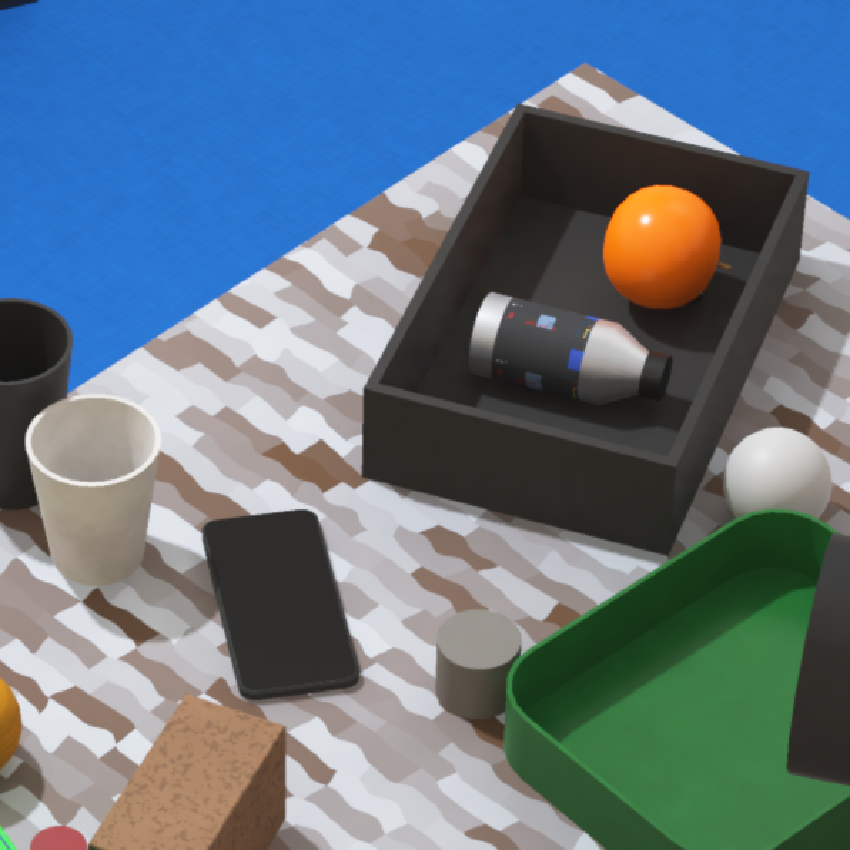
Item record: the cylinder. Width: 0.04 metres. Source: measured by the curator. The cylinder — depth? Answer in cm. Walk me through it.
True size ≈ 4.0 cm, as given
Opposite edges: (437, 662), (513, 665)
Apparent size = √((513 − 437)² + (665 − 662)²) = 76 px
Focal length ≈ 4310 px
Distance from the camera = focal length × true size / apparent size = 4310 × 4.0 / 76 = 226.8 cm
